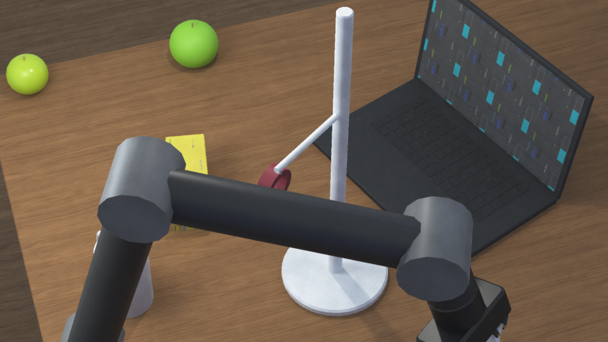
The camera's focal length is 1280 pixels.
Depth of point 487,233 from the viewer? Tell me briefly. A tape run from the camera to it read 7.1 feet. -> That's 7.1 feet.
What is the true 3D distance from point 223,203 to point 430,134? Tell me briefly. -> It comes to 2.8 feet.
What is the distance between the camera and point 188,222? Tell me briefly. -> Depth: 5.1 feet.
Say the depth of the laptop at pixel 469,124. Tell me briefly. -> It's 7.7 feet away.
